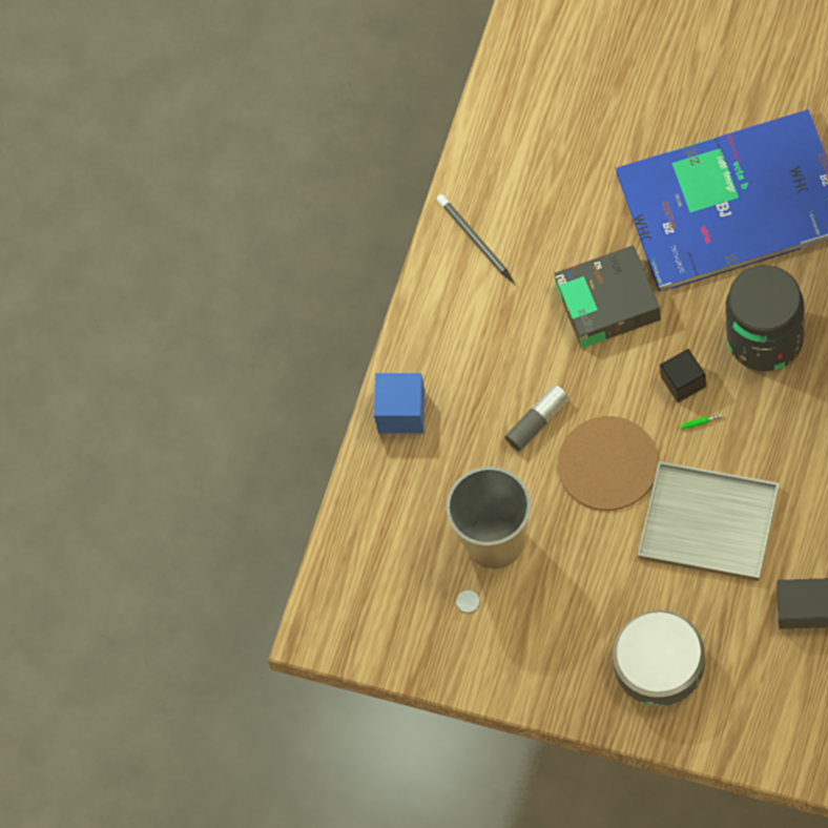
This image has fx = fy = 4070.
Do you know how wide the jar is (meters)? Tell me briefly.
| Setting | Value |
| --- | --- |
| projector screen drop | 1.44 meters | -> 0.07 meters
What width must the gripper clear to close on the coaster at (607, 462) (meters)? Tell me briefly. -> roughly 0.09 meters
